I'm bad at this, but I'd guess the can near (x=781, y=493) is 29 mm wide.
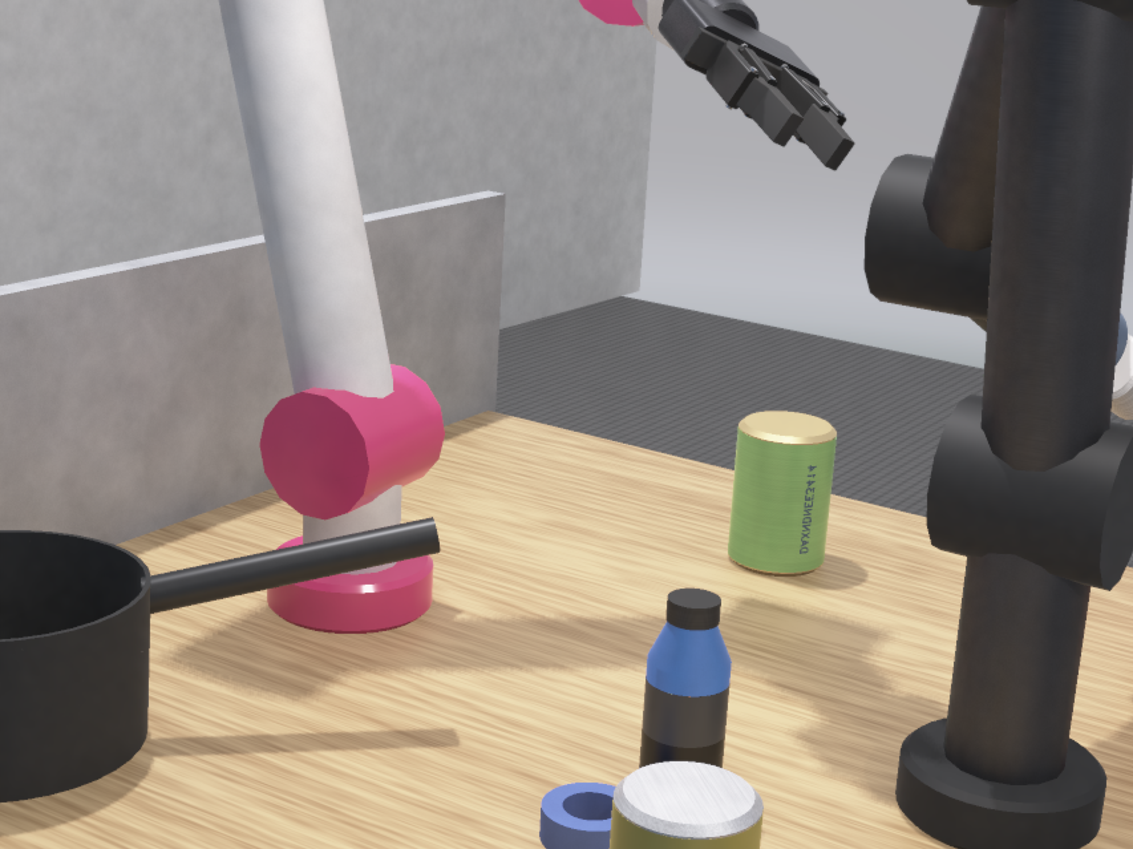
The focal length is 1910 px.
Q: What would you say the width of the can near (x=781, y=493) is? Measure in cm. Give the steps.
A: Depth ~ 142.6 cm
Endpoints: (734, 489), (829, 498)
Size in the image = sqrt((829 - 734)**2 + (498 - 489)**2) = 95 px
Real size = depth * size in the image / focal length = 142.6 * 95 / 1910 = 7.1 cm
